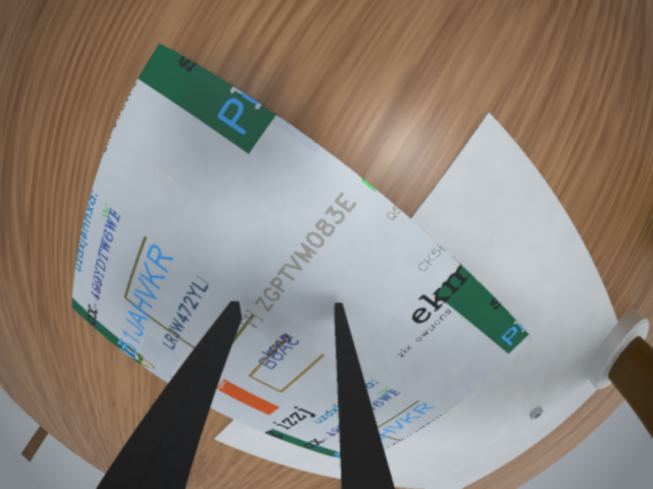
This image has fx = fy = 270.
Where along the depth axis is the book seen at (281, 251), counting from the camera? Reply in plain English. The depth at the book seen at (281, 251) is 10.9 cm.
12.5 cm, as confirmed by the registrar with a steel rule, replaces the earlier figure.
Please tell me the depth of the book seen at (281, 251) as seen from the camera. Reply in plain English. The book seen at (281, 251) has a depth from the camera of 12.5 cm.
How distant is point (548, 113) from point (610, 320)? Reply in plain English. The Euclidean distance from point (610, 320) to point (548, 113) measures 23 cm.
